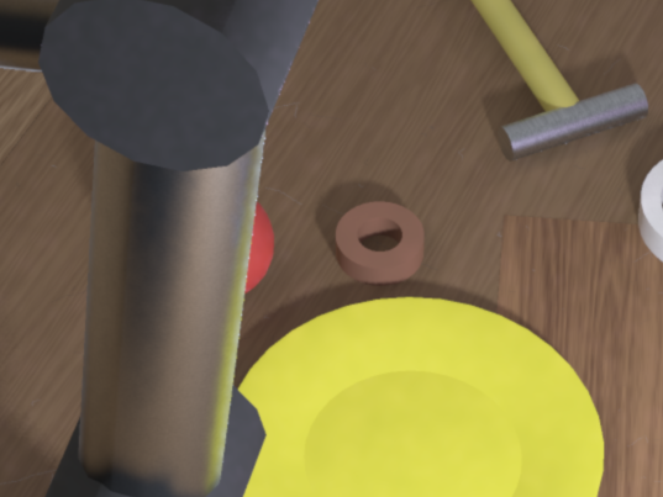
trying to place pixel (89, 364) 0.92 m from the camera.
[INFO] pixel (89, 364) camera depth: 1.4 m.
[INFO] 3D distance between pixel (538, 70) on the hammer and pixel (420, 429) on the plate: 0.33 m.
